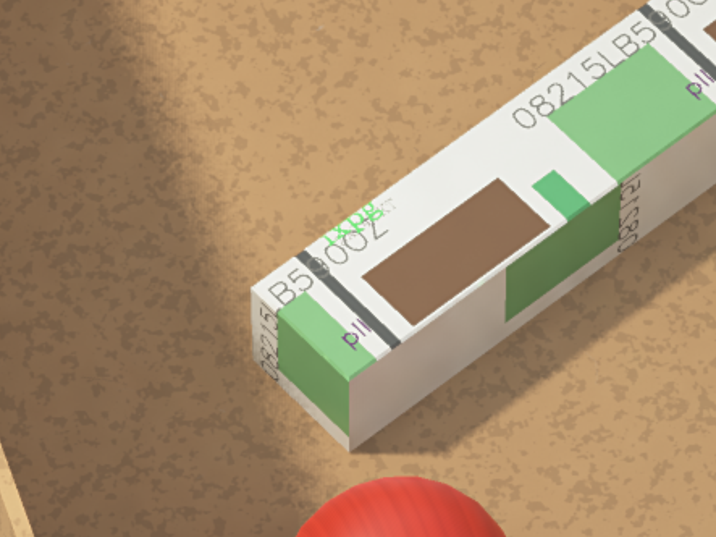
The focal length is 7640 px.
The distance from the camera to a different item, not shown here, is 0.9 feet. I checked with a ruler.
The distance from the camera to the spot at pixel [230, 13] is 7.3 feet.
